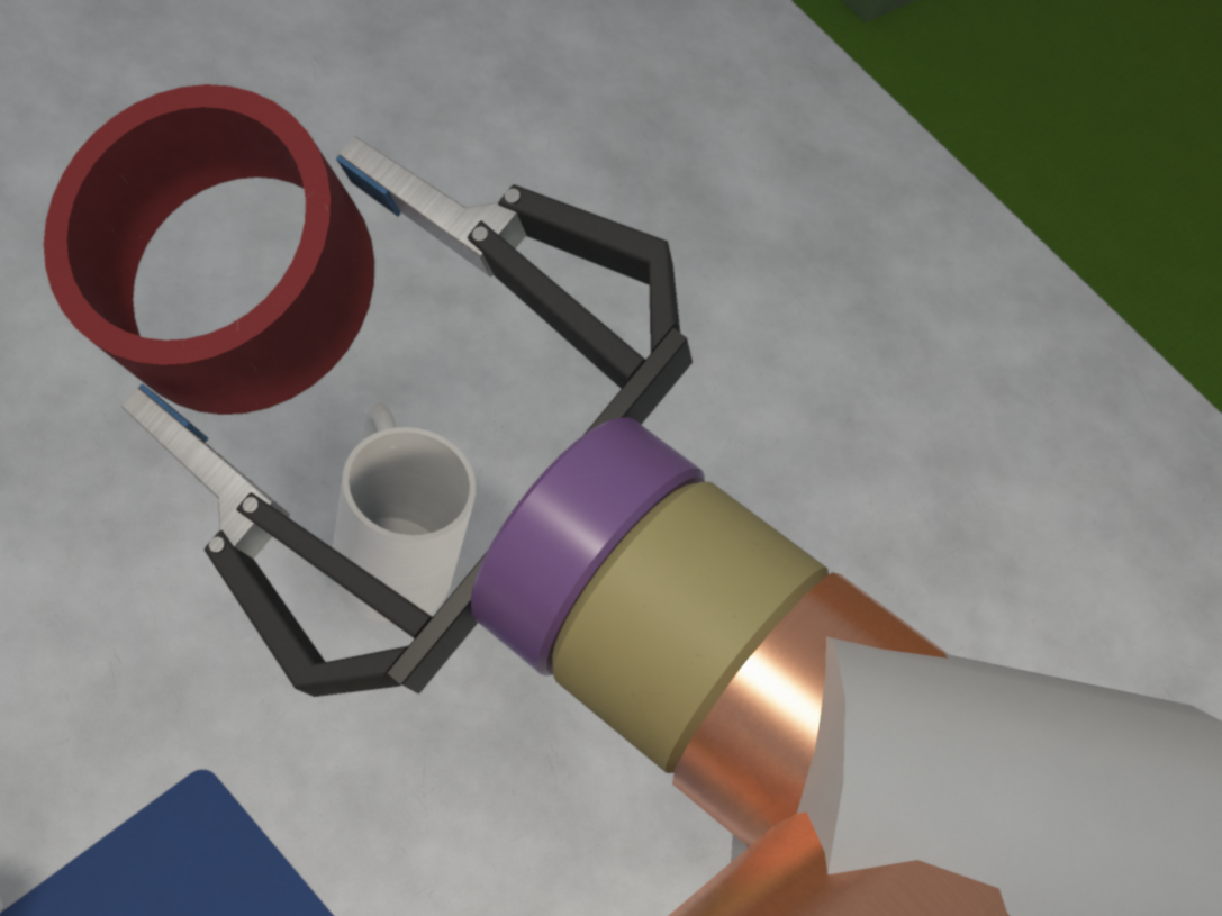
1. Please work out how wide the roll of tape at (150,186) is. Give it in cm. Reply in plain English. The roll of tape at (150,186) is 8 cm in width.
For the roll of tape at (150,186), the width is 8 centimeters.
